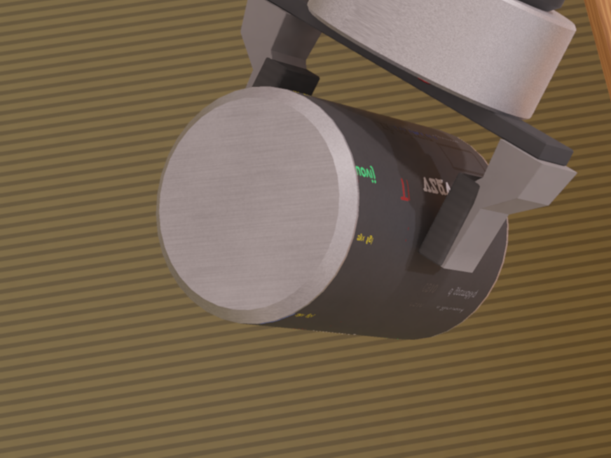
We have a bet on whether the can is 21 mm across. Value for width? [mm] 72 mm
